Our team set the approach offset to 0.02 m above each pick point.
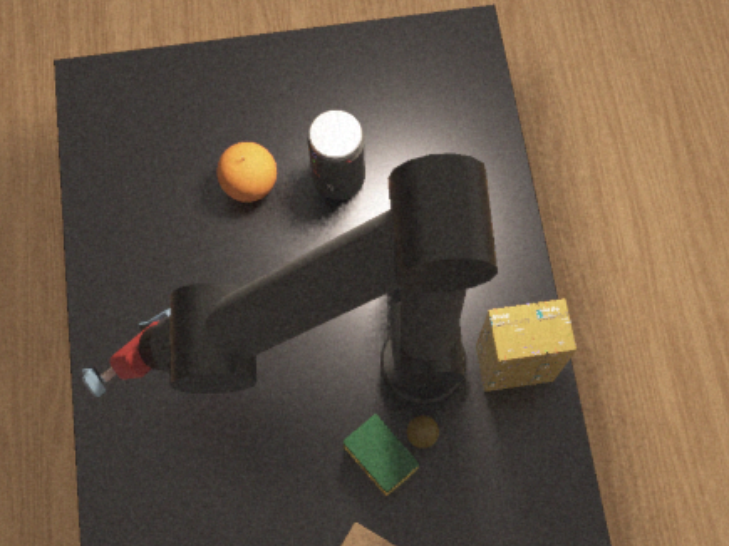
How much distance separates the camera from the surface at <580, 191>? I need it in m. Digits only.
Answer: 2.125
